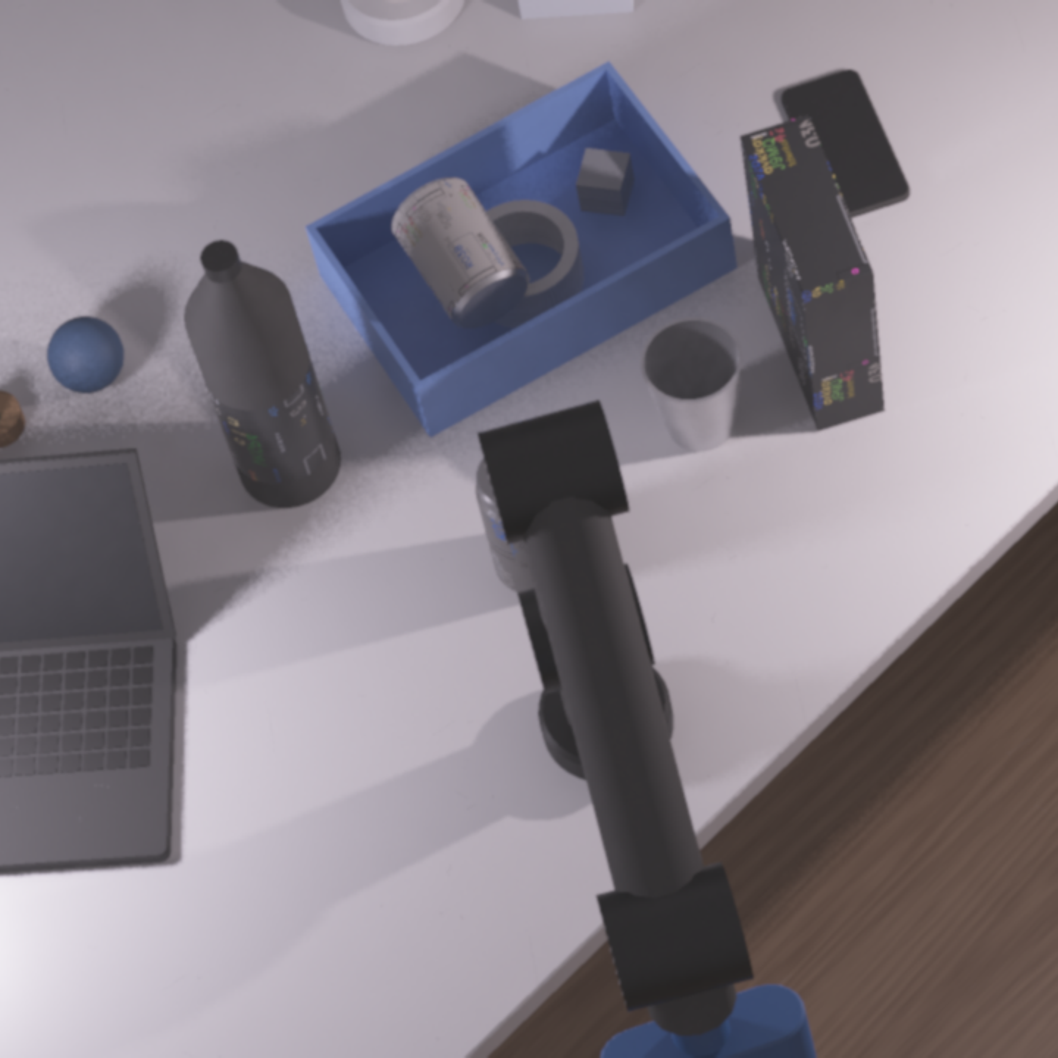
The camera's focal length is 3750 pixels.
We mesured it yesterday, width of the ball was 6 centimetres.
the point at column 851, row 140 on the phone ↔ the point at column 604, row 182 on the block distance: 20 centimetres
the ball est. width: 6 centimetres
